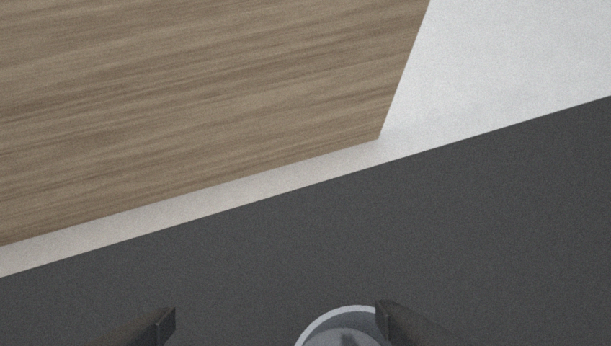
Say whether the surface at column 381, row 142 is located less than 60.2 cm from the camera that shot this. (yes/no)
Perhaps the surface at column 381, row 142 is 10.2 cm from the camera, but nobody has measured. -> No
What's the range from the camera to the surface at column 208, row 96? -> 71.8 cm
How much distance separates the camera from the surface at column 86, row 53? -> 55.7 cm
